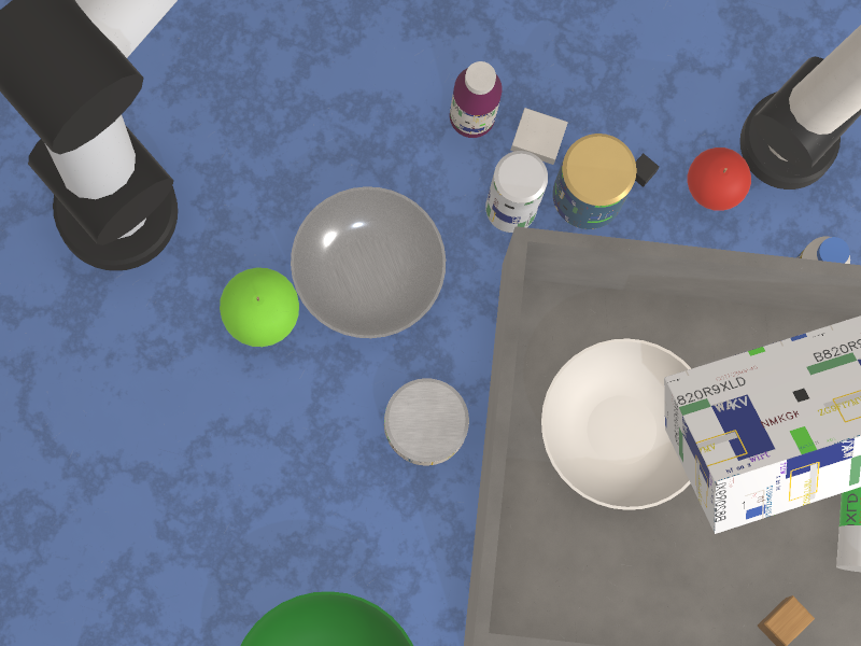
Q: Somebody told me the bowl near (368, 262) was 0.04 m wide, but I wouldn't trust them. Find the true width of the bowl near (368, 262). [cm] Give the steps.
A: Depth ≈ 224.6 cm
Endpoints: (314, 208), (421, 316)
Span in the image = √((421 − 314)² + (316 − 208)²) = 152 px
Focal length ≈ 2220 px
True span = depth × span in the image ÷ focal length = 224.6 × 152 ÷ 2220 = 15.4 cm
